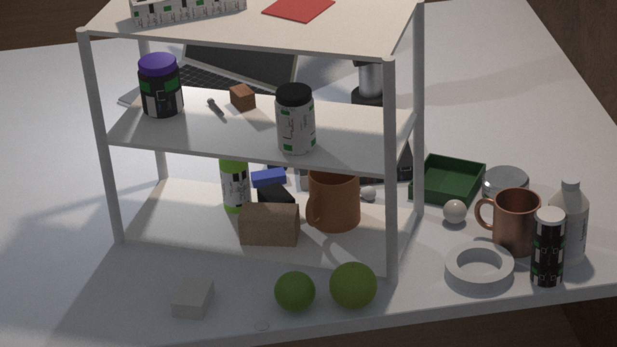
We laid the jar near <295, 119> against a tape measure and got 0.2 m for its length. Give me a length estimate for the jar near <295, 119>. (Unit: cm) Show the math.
Real size = 20.0 cm, as given
Answer: 20.0 cm
